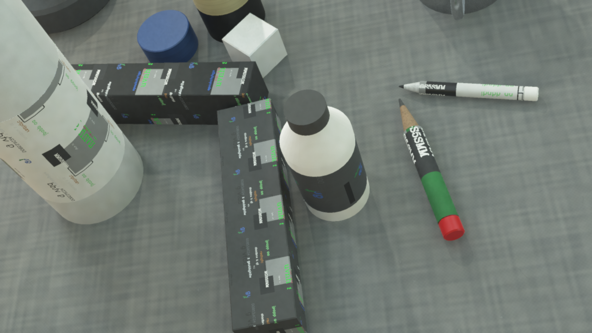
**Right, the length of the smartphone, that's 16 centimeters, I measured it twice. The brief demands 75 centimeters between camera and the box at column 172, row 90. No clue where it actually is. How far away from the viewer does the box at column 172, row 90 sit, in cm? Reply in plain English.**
Looks like 65 centimeters.

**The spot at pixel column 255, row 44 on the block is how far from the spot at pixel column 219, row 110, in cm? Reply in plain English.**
About 7 centimeters.

